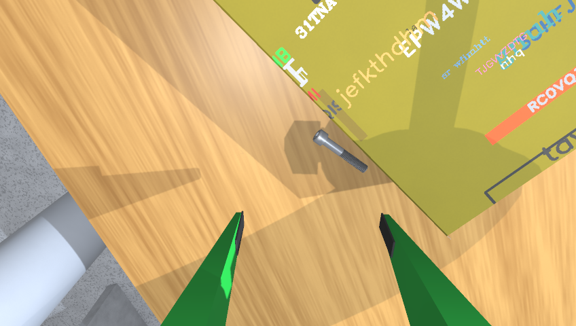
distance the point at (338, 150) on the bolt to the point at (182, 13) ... 124 mm
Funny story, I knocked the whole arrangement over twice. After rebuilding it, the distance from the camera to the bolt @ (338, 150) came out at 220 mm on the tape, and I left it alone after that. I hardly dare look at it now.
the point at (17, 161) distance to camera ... 1164 mm
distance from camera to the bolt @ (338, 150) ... 220 mm
